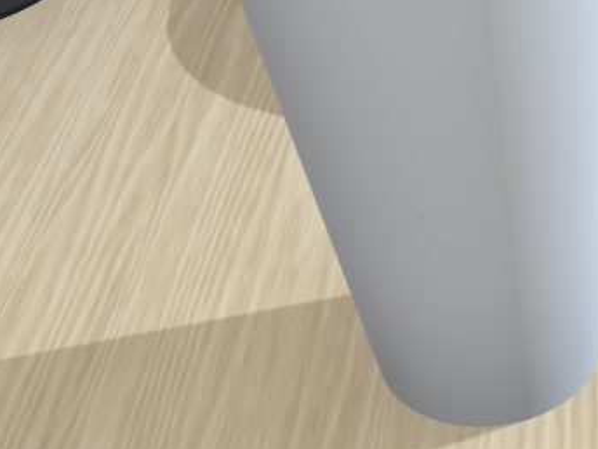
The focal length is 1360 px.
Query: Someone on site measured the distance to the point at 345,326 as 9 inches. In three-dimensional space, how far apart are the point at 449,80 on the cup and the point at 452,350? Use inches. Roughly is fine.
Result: 2
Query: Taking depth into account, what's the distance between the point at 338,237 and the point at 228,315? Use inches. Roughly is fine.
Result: 2
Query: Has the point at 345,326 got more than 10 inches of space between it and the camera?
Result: no
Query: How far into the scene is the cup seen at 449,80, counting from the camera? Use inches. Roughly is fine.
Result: 6
